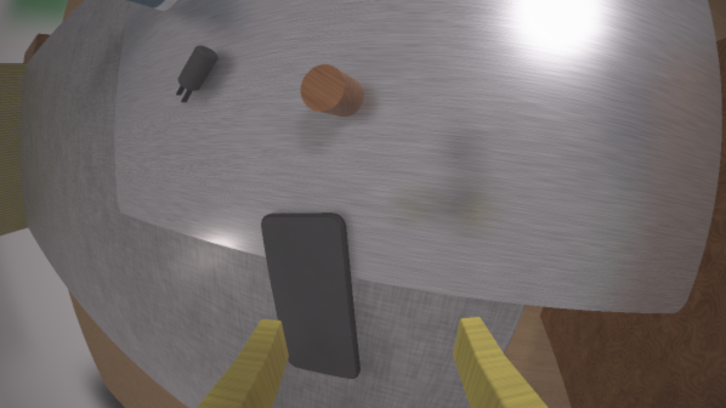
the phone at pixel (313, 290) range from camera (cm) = 23
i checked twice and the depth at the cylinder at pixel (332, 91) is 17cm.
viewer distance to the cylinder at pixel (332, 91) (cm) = 17
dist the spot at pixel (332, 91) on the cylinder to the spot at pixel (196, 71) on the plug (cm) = 15
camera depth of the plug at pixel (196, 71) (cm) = 22.1
